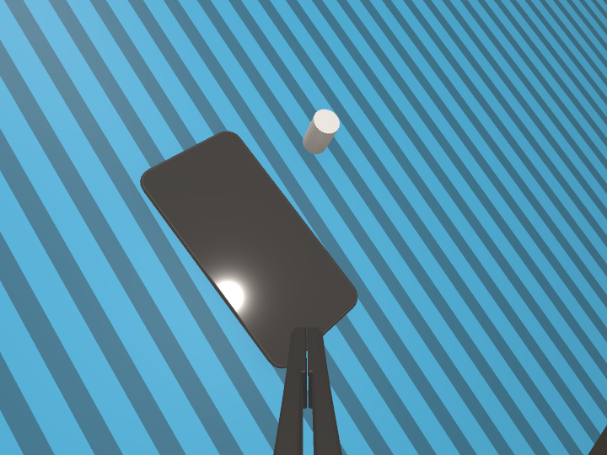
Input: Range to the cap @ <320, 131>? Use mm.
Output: 218
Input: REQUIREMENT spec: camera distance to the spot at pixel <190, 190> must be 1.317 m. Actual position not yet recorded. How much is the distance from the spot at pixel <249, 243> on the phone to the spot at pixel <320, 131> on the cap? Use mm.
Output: 93
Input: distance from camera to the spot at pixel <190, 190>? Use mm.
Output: 206
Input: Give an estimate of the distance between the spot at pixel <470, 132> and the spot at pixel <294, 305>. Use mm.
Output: 240
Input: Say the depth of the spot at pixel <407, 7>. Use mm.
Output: 321
